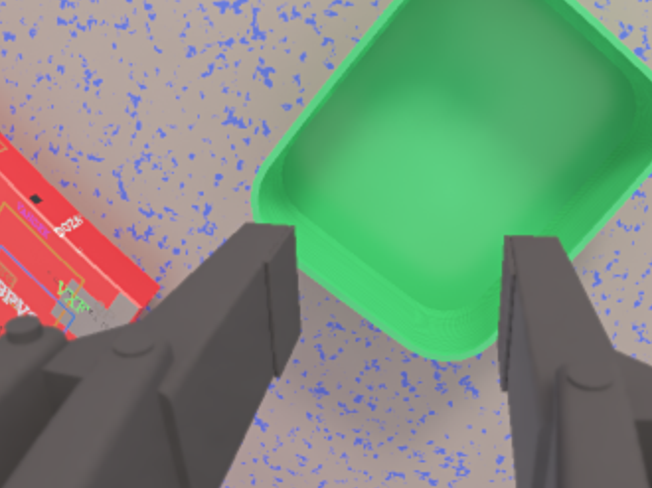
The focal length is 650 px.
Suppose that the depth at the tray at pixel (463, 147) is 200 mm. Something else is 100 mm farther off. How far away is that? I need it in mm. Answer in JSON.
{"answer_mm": 300}
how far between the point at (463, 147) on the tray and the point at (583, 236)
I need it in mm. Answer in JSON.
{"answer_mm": 49}
